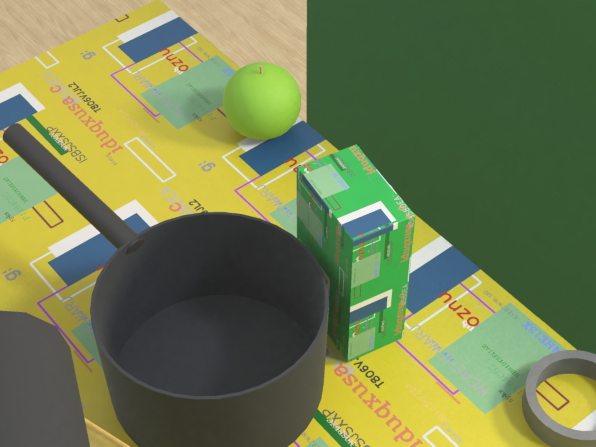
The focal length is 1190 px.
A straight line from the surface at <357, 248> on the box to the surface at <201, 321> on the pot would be 21.3 centimetres long.
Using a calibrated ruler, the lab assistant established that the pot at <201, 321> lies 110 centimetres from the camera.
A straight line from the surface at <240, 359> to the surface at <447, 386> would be 18.7 centimetres long.
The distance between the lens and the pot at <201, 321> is 110 centimetres.
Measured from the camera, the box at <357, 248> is 95.9 centimetres away.
